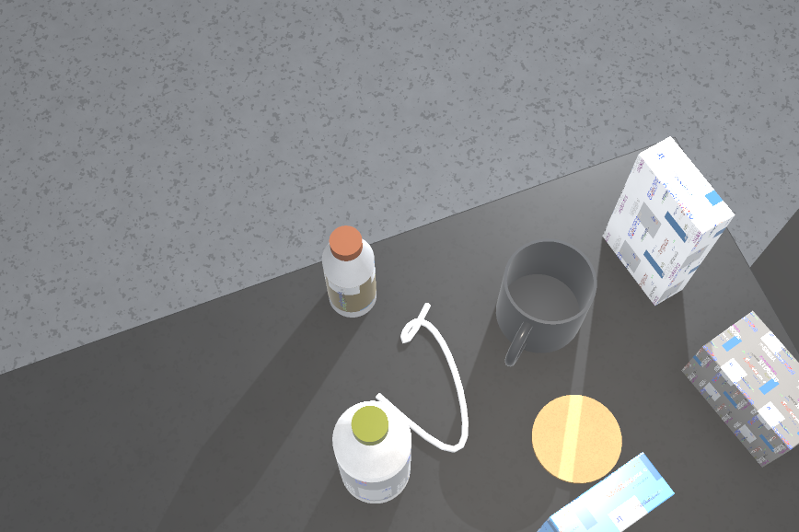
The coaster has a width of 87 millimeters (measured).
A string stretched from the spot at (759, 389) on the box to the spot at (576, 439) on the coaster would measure 176 millimeters.
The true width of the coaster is 87 millimeters.
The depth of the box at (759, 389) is 892 millimeters.
